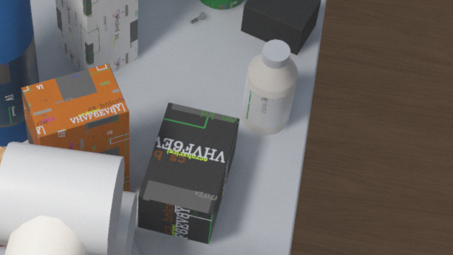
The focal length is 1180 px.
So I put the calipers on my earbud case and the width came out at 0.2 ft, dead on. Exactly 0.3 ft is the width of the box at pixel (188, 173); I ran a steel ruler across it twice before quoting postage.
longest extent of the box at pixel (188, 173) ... 0.5 ft
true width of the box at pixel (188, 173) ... 0.3 ft
